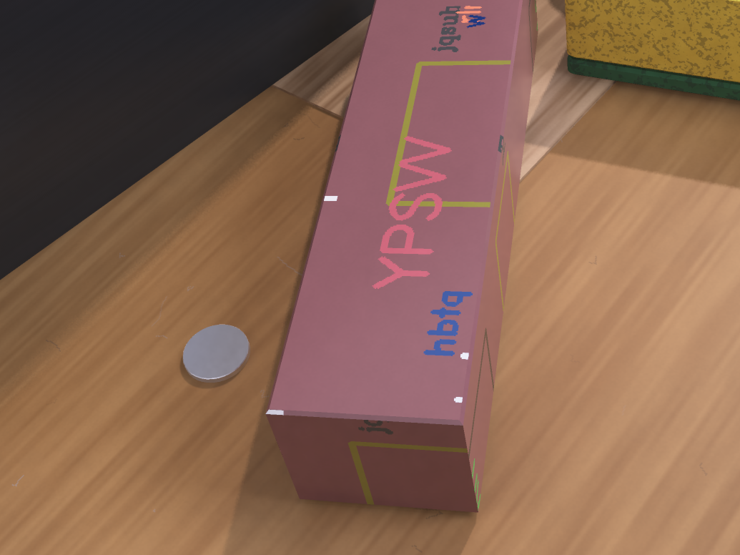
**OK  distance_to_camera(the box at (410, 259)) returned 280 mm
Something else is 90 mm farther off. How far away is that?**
370 mm

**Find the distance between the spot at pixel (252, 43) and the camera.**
376 mm

